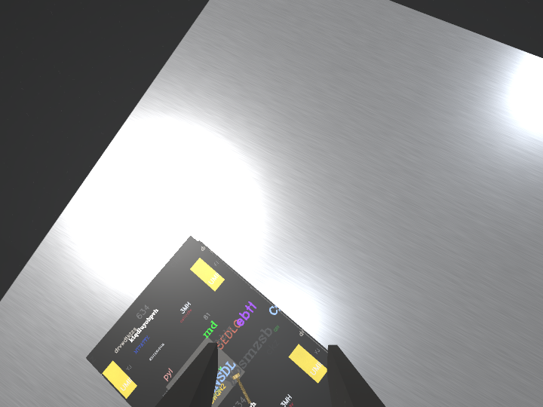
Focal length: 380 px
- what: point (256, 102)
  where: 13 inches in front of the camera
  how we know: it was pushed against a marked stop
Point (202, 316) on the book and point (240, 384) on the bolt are 2 inches apart.
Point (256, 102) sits 13 inches from the camera.
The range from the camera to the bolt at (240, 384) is 9.8 inches.
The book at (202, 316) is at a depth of 10.5 inches.
